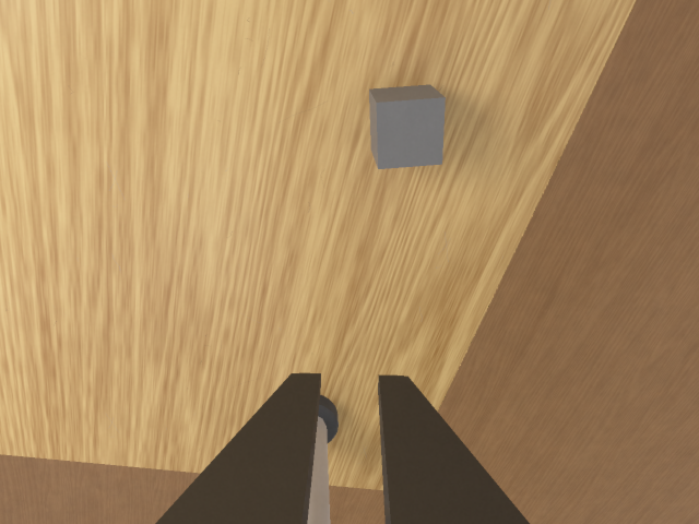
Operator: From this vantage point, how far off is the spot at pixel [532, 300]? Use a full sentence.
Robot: The camera sees the spot at pixel [532, 300] at a depth of 164.6cm.
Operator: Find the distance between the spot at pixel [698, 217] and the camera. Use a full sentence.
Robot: The spot at pixel [698, 217] sits 152.3cm from the camera.
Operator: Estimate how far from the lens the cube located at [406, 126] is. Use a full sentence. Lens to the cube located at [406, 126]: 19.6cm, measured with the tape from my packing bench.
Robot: The camera sees the cube located at [406, 126] at a depth of 19.6cm.
